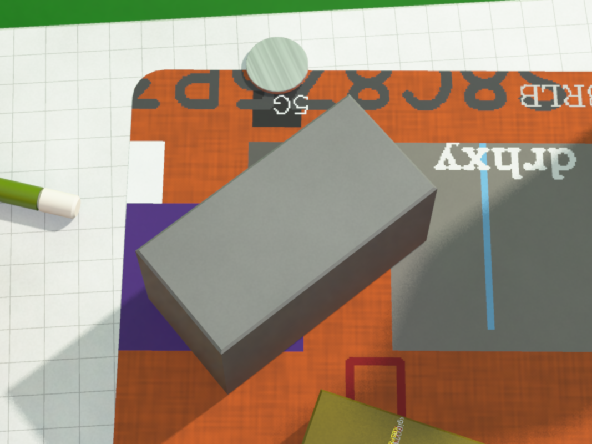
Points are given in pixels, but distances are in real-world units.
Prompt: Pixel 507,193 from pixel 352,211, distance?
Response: Straight line: 7.8 centimeters.

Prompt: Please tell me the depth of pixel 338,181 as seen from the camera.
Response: It's about 47.5 centimeters away.

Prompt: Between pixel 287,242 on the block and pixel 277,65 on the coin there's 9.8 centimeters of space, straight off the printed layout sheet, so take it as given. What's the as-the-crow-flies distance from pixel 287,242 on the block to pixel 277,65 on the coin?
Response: 9.8 centimeters

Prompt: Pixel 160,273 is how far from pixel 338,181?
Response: Straight line: 6.4 centimeters.

